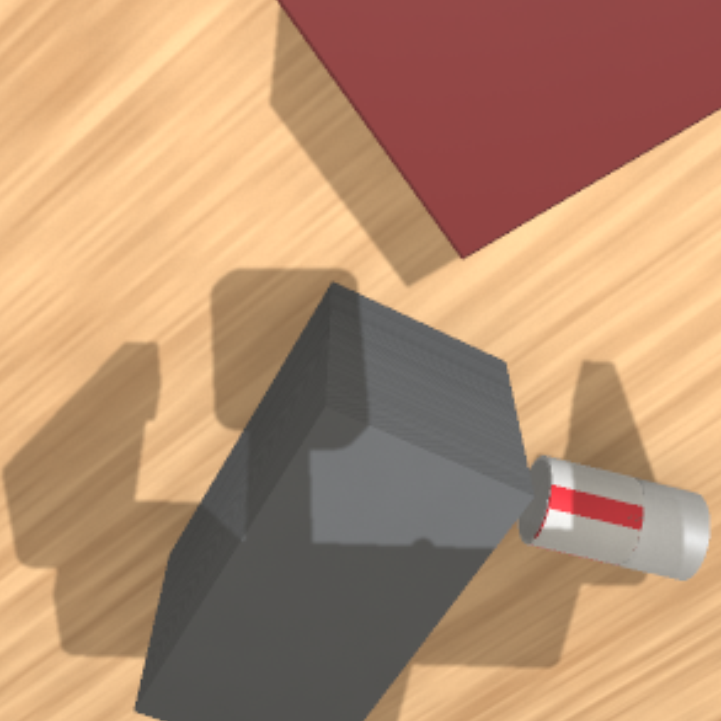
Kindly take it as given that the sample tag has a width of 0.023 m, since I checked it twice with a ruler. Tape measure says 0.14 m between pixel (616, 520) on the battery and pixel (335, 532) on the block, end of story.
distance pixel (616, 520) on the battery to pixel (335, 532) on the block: 0.14 m
